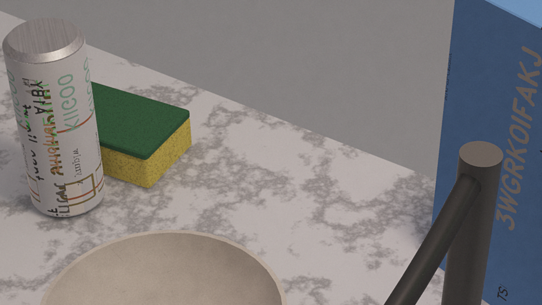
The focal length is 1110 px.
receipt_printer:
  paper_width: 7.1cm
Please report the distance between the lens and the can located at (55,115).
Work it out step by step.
Actual size ≈ 5.2 cm
Opposite edges: (16, 123), (94, 112)
Apparent size = √((94 - 16)² + (123 - 112)²) = 79 px
Depth = focal length × actual size / apparent size = 1110 × 5.2 / 79 = 73.1 cm
